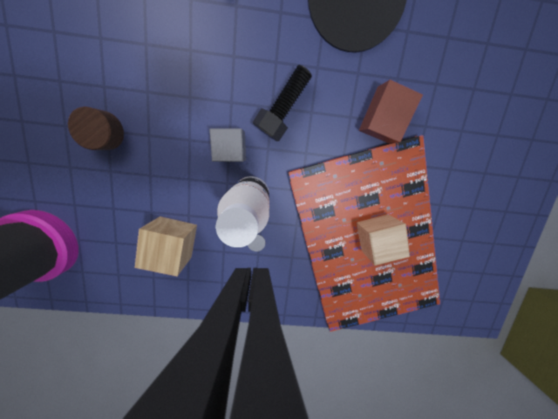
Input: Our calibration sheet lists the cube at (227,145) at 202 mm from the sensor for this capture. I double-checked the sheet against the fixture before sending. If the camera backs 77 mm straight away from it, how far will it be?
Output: 279 mm
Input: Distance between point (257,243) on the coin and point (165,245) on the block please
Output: 94 mm
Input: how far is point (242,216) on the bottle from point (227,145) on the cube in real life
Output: 94 mm
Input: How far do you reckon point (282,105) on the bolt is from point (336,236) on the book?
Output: 145 mm
